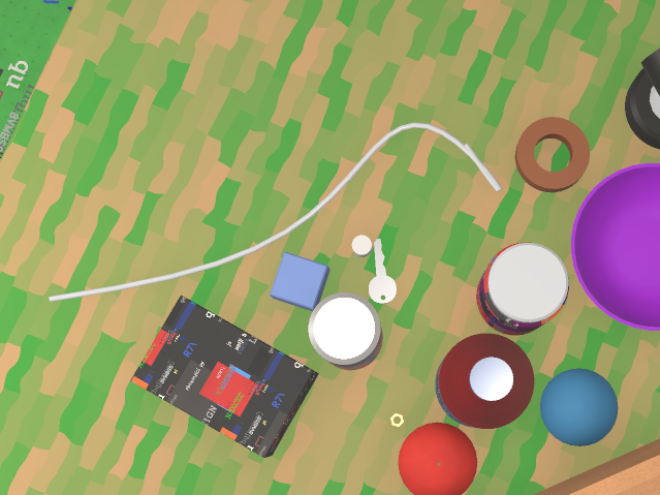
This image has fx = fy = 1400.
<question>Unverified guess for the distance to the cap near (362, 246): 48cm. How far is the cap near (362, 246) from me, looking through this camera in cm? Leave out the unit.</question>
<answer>114.5</answer>
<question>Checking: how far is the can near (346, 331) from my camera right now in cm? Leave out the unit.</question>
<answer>102.2</answer>
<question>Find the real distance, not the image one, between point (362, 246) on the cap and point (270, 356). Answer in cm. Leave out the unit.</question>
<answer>12.5</answer>
